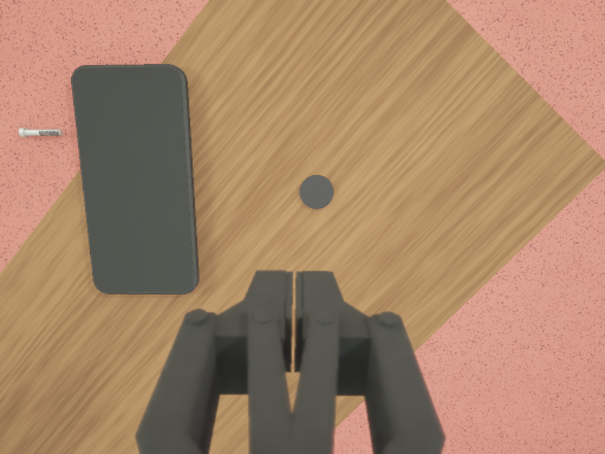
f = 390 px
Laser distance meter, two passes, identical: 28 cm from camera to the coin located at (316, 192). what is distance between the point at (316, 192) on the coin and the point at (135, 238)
It comes to 13.5 cm.
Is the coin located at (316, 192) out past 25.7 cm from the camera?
Yes
